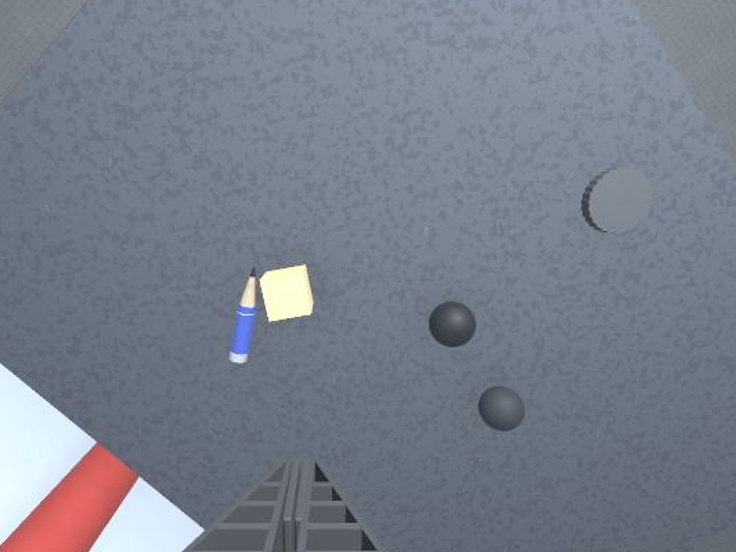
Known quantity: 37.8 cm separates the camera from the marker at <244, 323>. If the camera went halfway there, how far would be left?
18.9 cm
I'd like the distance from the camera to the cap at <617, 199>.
about 39.4 cm
